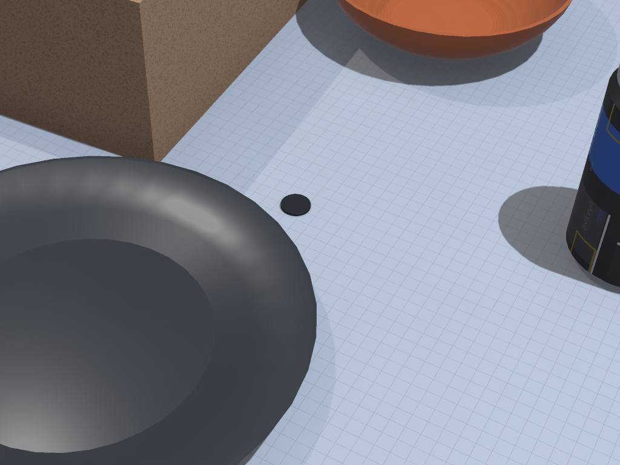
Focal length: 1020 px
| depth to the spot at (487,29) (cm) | 77.3 |
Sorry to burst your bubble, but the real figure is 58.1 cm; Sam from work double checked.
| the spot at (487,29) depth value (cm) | 58.1 |
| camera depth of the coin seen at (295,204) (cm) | 47.2 |
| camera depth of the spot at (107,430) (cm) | 37.8 |
